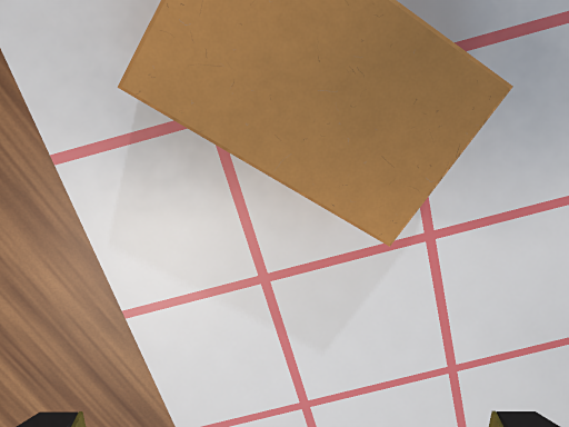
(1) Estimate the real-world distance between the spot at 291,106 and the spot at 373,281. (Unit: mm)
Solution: 73
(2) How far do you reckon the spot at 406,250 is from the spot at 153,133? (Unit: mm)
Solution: 84
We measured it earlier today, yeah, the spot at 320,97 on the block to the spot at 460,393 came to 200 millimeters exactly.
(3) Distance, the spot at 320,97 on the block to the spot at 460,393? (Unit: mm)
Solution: 200
